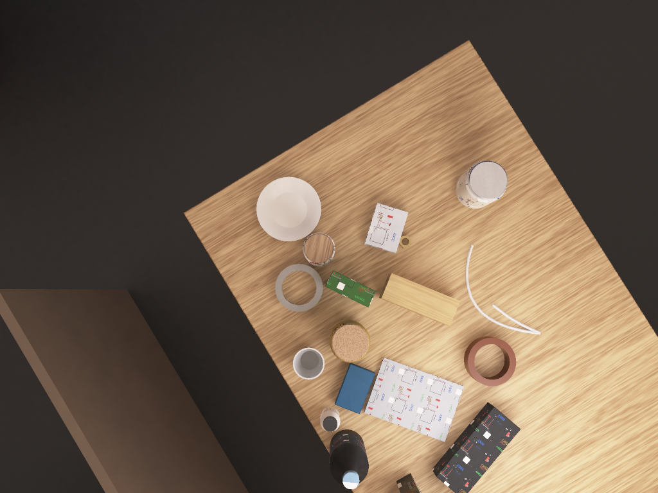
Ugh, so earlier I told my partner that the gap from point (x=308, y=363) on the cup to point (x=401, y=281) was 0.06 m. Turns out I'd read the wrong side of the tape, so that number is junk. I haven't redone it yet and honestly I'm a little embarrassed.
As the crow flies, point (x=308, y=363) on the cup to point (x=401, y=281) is 0.28 m.
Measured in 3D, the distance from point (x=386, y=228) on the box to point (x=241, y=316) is 0.82 m.
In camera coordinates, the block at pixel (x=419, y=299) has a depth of 1.63 m.
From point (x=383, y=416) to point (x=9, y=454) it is 1.3 m.
